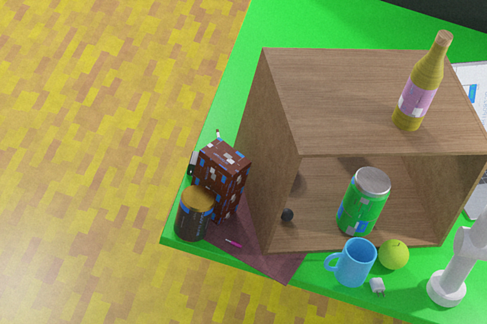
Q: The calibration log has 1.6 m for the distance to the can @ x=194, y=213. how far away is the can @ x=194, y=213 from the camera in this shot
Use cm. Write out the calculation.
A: Depth: about 160.0 cm (as stated)
No estimate is needed, so the answer is 160.0 cm.
